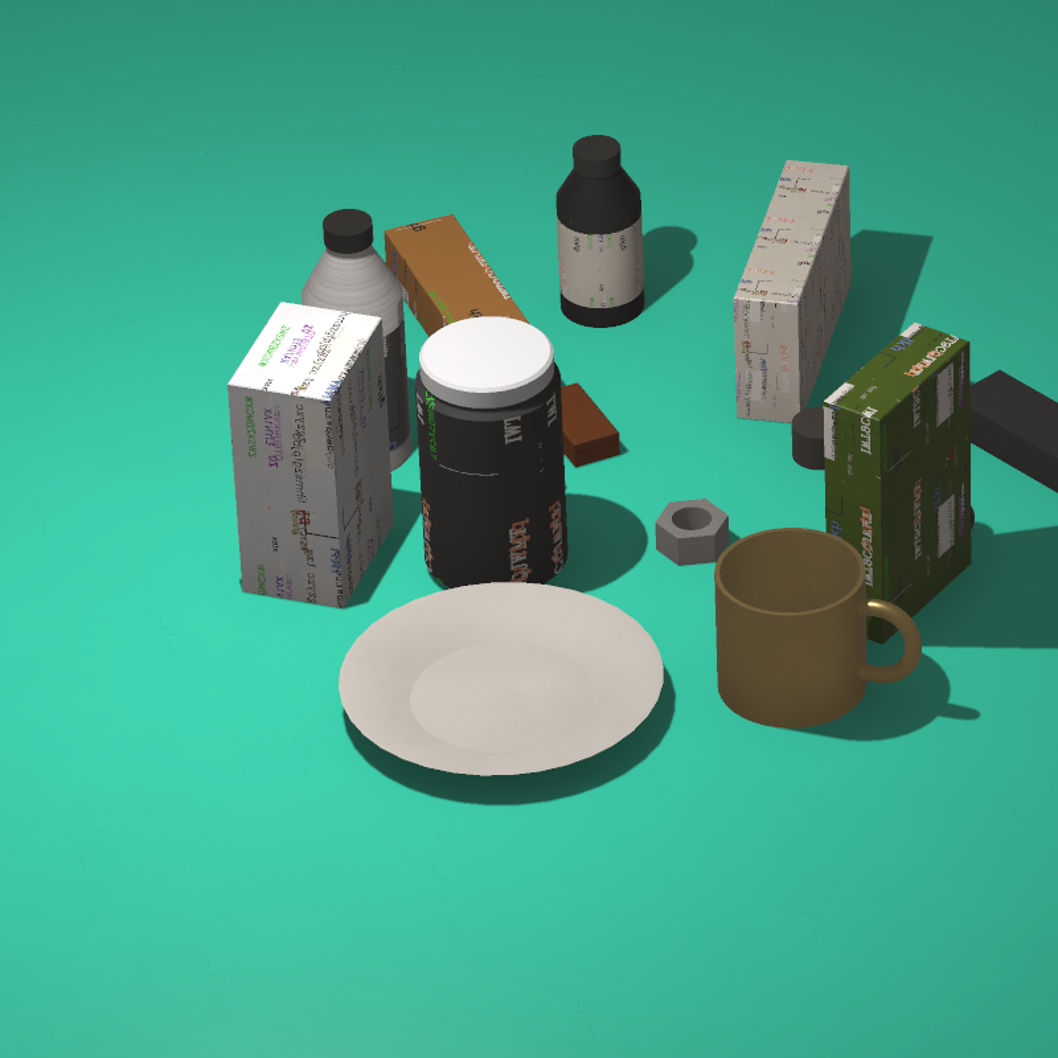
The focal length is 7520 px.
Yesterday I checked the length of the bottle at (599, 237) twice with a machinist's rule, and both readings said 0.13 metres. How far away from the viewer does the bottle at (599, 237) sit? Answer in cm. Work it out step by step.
True span = 13.0 cm (given)
Edges: (596, 135), (603, 326)
Span in the image = √((603 − 596)² + (326 − 135)²) = 191 px
Distance from the camera = focal length × true span ÷ span in the image = 7520 × 13.0 ÷ 191 = 511.8 cm
